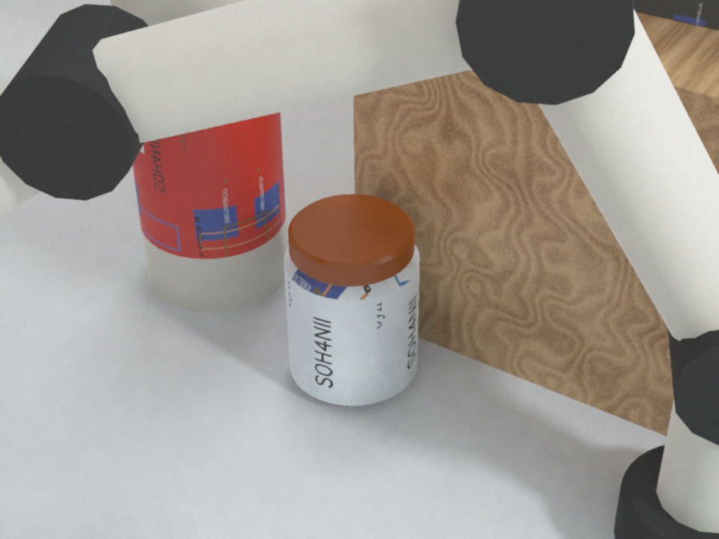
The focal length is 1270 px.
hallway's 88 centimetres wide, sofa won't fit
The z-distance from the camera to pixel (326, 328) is 65.6 centimetres.
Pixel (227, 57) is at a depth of 48.6 centimetres.
